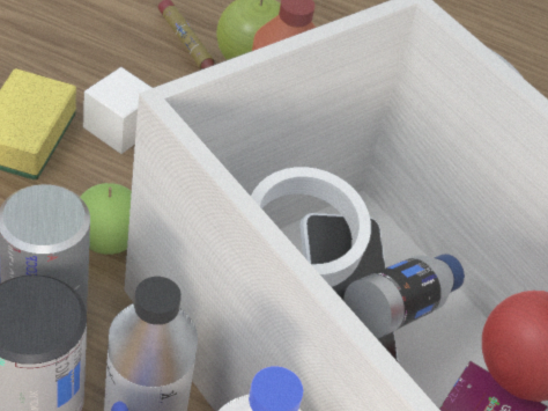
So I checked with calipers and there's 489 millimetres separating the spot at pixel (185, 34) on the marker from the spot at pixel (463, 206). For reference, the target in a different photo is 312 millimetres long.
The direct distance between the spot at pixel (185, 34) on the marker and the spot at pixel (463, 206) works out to 489 millimetres.
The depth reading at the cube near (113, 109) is 1345 millimetres.
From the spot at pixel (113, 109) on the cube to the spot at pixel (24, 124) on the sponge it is 106 millimetres.
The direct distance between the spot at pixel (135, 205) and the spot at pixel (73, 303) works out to 135 millimetres.
